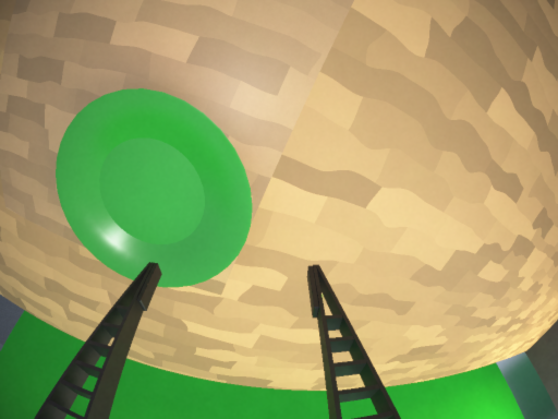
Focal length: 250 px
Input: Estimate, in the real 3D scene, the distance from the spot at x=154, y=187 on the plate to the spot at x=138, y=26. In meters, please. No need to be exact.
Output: 0.12 m.
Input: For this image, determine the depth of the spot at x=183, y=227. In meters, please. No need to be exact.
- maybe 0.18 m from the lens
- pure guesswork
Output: 0.19 m.
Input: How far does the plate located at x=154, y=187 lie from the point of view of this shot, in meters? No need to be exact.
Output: 0.17 m.
